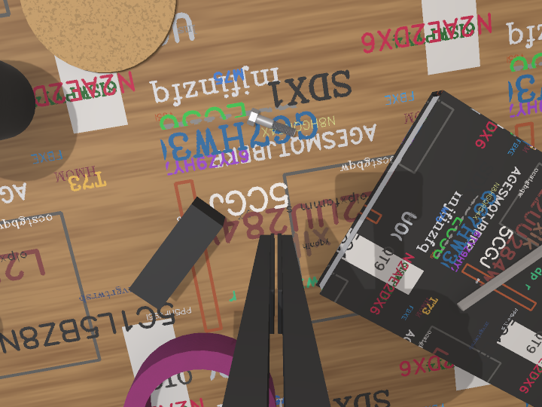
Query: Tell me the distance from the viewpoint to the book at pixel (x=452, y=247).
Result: 27.5 centimetres
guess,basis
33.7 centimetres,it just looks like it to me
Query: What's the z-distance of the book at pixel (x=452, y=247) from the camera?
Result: 27.5 centimetres
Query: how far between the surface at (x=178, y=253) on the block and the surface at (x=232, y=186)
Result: 5.7 centimetres
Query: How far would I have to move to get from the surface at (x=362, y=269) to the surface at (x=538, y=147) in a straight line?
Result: 14.6 centimetres
